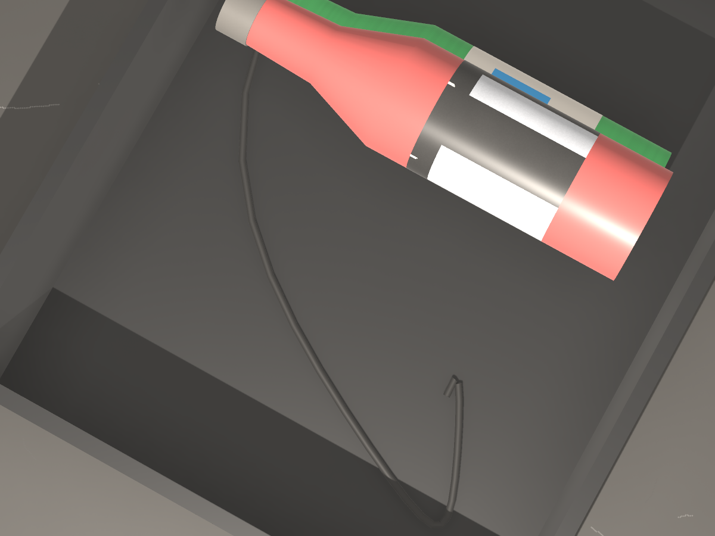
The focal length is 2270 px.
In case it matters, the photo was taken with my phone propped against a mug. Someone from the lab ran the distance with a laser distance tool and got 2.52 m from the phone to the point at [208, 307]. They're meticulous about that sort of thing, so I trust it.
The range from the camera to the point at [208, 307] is 2.52 m.
